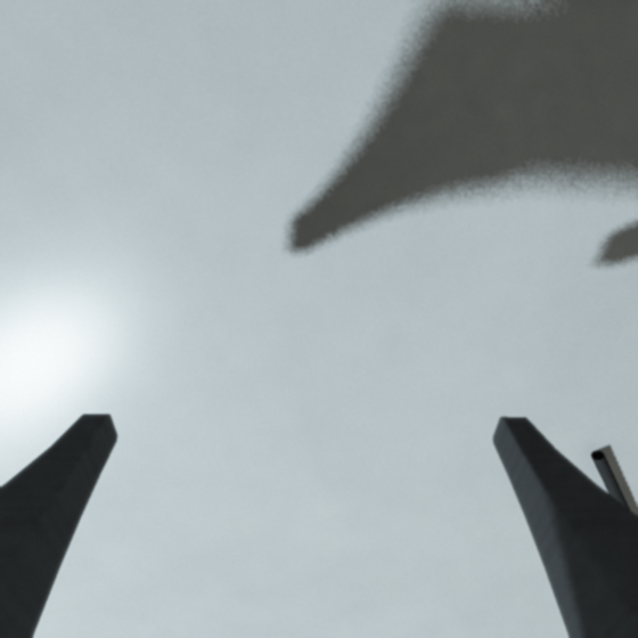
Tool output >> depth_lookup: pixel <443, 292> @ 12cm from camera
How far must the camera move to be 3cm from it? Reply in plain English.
That would be 9cm.

